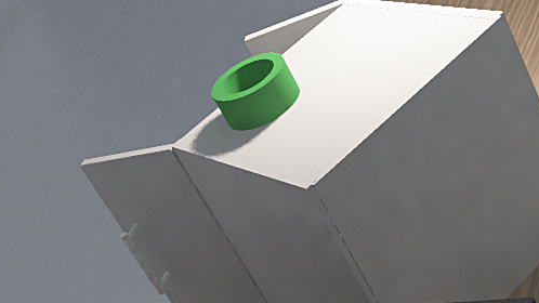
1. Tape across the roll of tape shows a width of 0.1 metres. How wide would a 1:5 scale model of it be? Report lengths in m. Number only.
0.02
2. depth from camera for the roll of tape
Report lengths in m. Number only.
1.48
